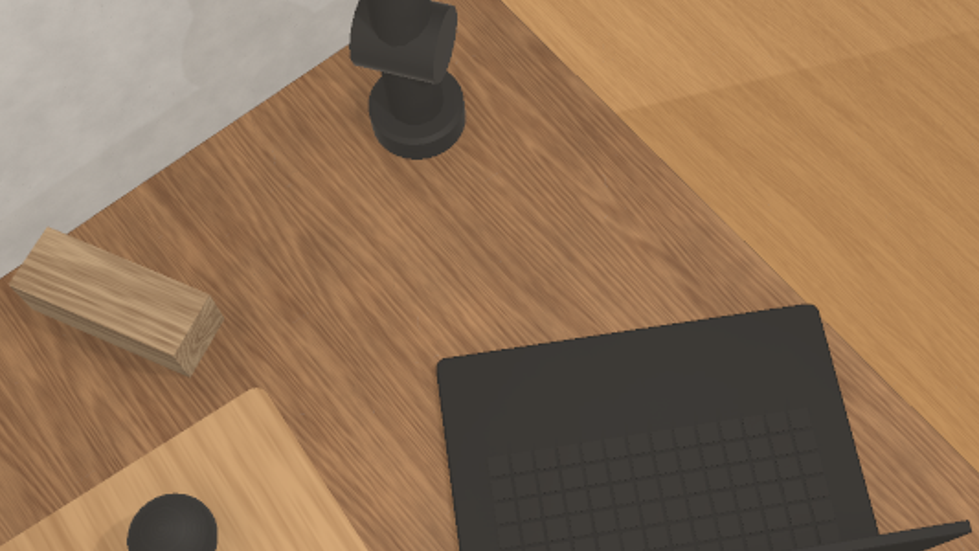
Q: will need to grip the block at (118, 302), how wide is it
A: 65 millimeters
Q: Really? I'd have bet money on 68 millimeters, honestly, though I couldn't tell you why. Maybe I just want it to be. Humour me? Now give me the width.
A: 65 millimeters
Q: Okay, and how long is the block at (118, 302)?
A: 164 millimeters
